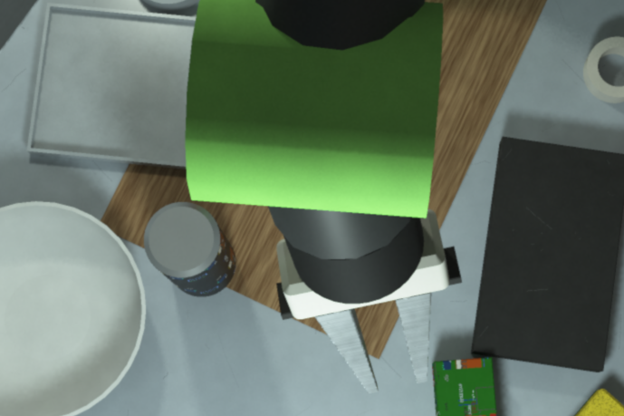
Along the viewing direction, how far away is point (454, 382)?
1043 mm or so.
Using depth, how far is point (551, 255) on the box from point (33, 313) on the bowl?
Somewhere around 403 mm.
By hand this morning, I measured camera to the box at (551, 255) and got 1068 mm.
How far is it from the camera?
The answer is 1068 mm.
